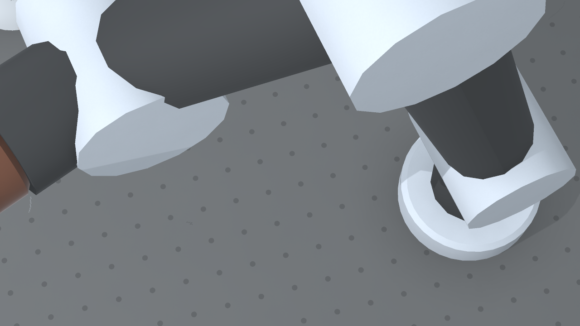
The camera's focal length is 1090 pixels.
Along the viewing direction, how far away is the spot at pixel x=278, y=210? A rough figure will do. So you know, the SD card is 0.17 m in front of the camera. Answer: 0.81 m
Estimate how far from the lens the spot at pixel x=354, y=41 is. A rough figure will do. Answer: 0.36 m
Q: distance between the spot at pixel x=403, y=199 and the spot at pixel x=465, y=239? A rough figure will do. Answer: 0.05 m
